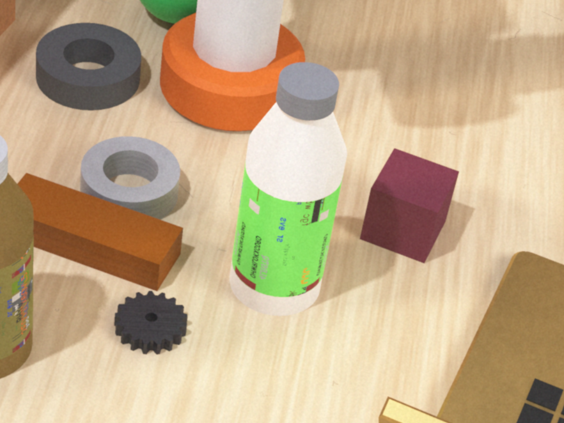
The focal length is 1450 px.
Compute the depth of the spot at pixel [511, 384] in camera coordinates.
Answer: 75.8 centimeters
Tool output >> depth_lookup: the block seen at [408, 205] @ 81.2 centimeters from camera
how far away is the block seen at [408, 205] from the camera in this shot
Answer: 81.2 centimeters
